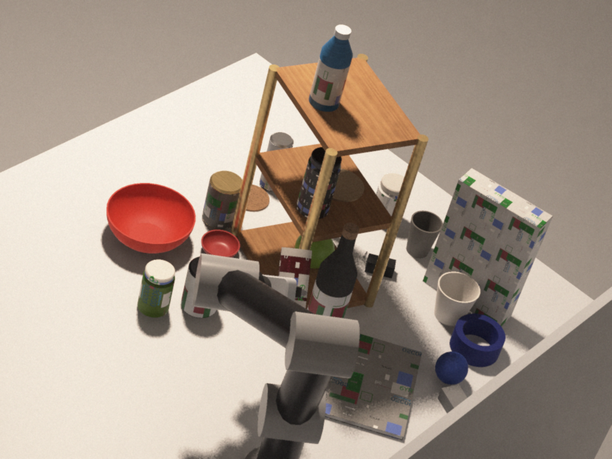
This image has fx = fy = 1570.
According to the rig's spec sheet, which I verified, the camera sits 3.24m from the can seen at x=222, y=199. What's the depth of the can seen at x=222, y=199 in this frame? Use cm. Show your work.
Depth = 324.0 cm, as given
There's nothing to calculate: the depth is 324.0 cm.
